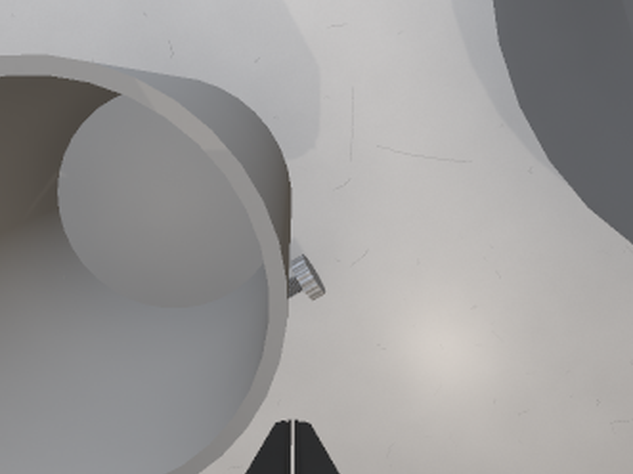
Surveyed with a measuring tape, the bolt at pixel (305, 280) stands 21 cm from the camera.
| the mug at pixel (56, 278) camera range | 19.5 cm |
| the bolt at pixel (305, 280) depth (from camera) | 21 cm |
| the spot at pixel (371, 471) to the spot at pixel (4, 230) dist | 17.2 cm |
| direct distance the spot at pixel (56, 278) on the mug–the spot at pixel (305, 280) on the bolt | 8.7 cm |
